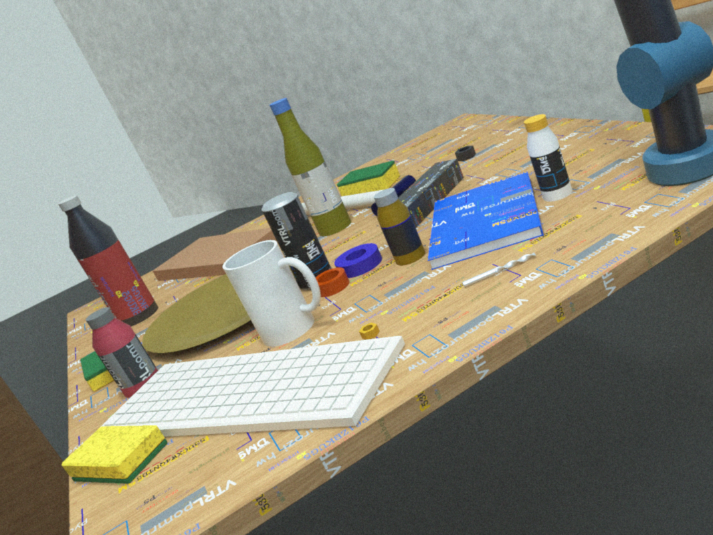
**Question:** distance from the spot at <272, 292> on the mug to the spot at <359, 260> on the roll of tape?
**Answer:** It's about 0.167 m.

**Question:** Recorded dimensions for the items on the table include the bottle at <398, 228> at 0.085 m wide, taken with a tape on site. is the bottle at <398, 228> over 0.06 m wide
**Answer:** Yep.

